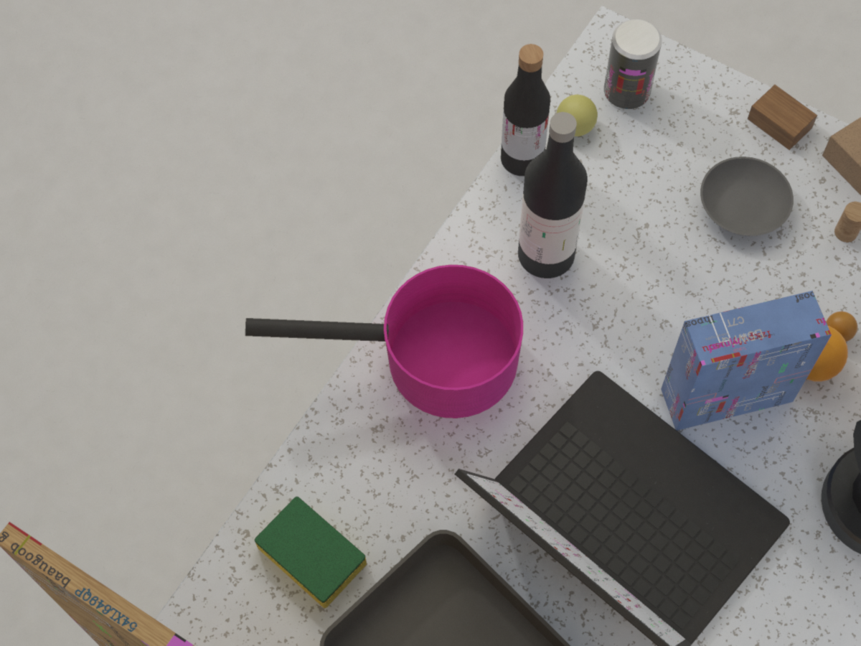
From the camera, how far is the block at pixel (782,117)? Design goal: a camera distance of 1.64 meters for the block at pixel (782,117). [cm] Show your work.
True size ≈ 8.0 cm
Opposite edges: (758, 99), (805, 134)
Apparent size = sqrt((805 - 758)^2 + (134 - 99)^2) = 59 px
Focal length ≈ 1370 px
Distance from the camera = focal length * true size / apparent size = 1370 * 8.0 / 59 = 185.8 cm
